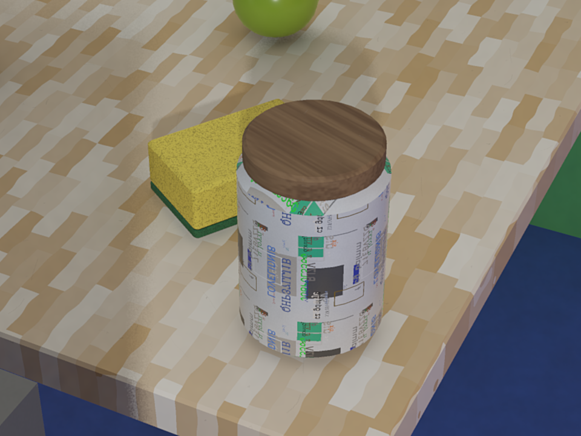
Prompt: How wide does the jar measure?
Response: roughly 77 mm

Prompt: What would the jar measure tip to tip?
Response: roughly 138 mm

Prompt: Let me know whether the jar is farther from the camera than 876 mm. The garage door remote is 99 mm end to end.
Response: no

